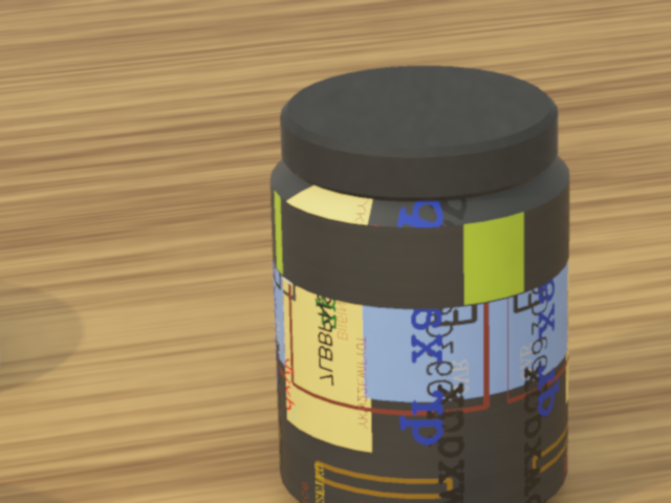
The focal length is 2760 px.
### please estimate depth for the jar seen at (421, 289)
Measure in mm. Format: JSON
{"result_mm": 722}

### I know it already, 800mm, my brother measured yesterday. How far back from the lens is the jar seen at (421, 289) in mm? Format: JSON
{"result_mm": 800}

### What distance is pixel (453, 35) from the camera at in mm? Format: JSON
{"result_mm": 1332}

